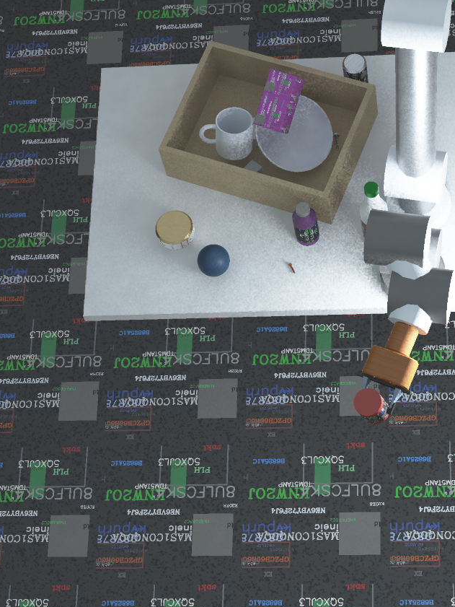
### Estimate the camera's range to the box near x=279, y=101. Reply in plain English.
The depth is 3.85 metres.

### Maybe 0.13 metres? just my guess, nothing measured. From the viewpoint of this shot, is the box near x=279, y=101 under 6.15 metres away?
yep

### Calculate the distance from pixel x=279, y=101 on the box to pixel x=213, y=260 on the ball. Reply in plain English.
Roughly 0.38 metres.

